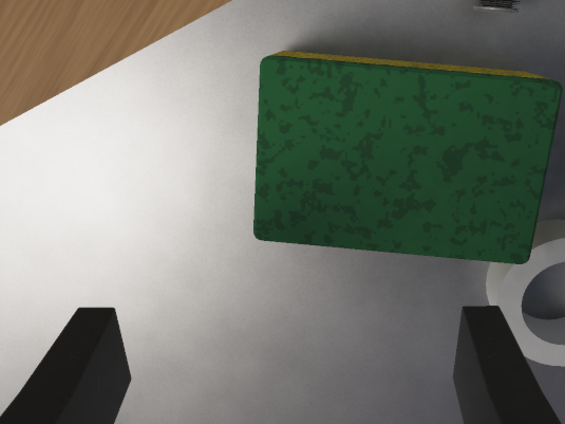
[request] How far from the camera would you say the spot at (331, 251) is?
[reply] ~22.5 cm.
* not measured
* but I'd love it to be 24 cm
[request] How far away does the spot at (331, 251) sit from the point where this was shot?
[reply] ~22.5 cm.
